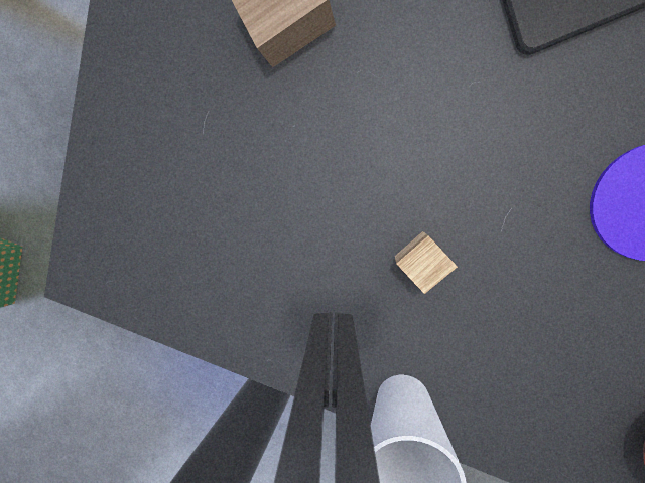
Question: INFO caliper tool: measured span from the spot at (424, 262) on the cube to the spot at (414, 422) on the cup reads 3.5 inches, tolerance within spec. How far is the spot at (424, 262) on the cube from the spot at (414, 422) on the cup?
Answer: 3.5 inches

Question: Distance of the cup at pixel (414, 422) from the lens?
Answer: 6.3 inches

